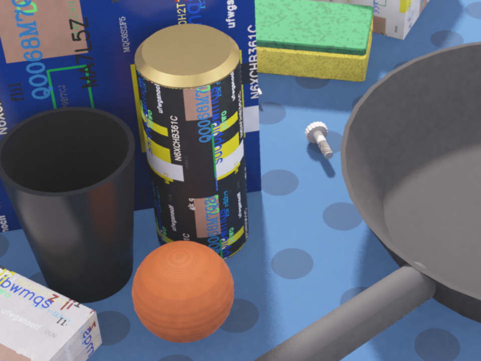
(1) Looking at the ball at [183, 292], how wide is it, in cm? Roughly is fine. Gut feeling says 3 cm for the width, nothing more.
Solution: 5
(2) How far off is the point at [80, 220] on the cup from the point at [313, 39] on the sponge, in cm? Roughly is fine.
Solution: 25
